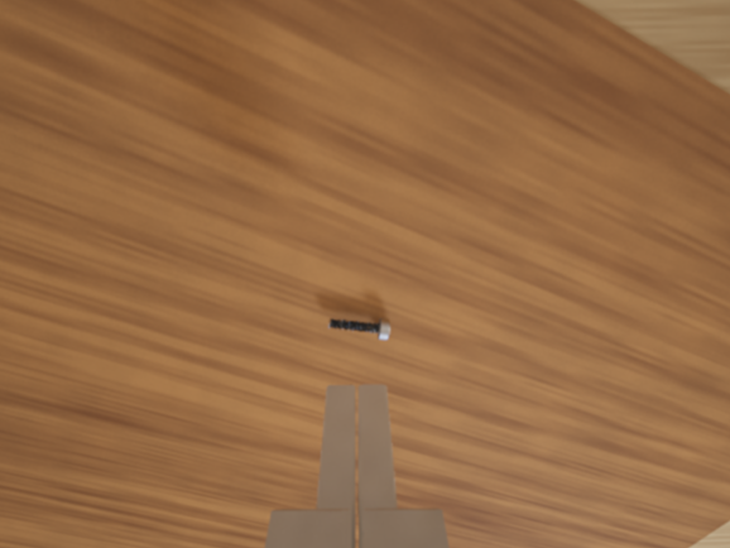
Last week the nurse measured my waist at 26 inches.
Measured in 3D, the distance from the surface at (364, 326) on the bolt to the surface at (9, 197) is 5.7 inches.
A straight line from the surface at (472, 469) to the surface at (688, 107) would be 8 inches long.
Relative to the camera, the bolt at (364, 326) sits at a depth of 7 inches.
